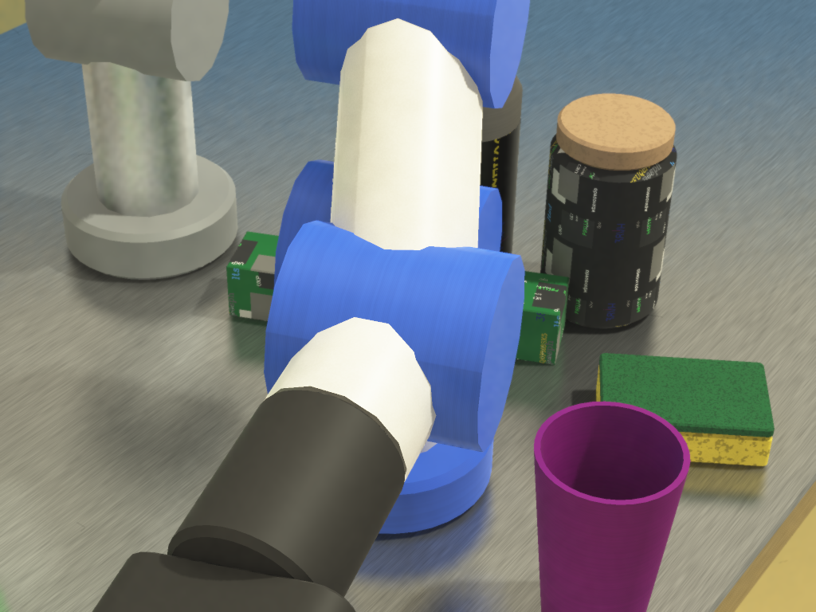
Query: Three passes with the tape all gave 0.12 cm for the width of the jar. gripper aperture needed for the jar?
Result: It looks closer to 7.2 cm, so I'd double-check that 0.12 cm.
